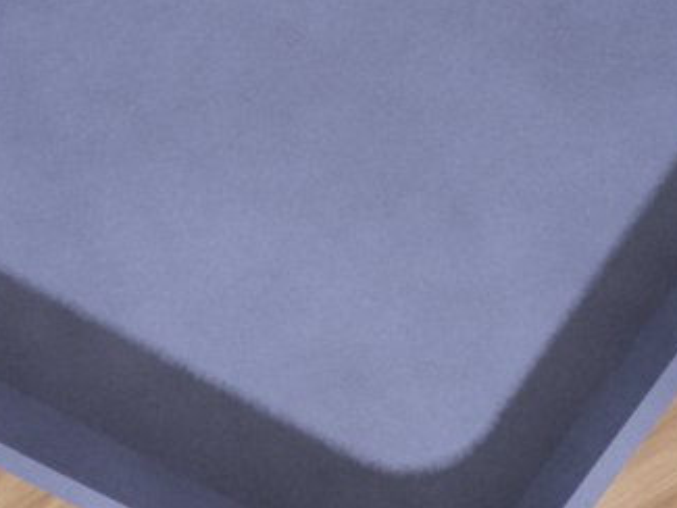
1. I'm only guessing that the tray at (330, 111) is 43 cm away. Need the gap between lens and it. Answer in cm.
23.8cm.
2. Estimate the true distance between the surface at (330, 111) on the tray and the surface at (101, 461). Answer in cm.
9.6cm.
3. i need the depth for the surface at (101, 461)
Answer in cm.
25.8cm.
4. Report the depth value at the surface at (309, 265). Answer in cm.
25.1cm.
